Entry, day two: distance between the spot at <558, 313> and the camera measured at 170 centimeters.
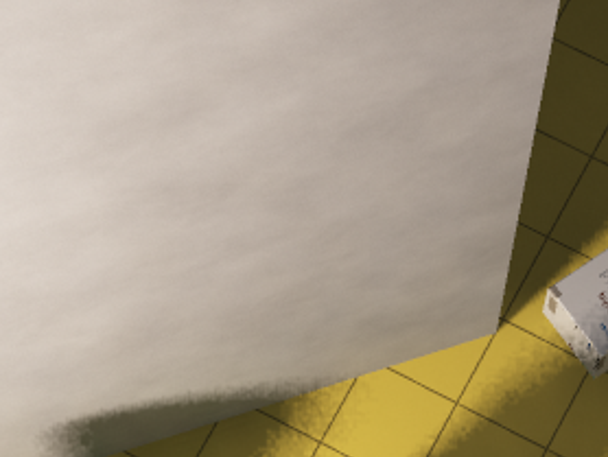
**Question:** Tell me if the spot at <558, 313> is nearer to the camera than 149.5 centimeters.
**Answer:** no

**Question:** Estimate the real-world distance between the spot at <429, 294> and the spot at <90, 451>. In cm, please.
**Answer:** approx. 23.2 centimeters

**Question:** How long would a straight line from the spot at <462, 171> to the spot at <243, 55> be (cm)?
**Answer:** approx. 25.2 centimeters

